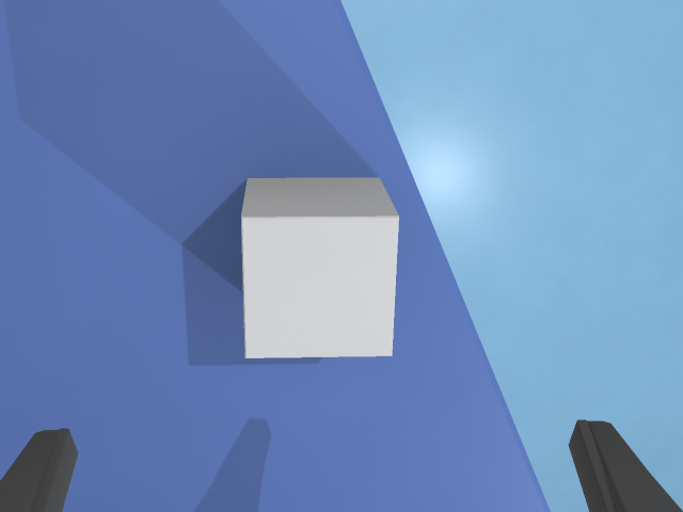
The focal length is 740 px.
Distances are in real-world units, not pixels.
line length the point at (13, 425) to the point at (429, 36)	73.9cm
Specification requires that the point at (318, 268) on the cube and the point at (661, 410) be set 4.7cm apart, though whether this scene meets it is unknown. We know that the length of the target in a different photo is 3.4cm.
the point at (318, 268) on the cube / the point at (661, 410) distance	103.7cm
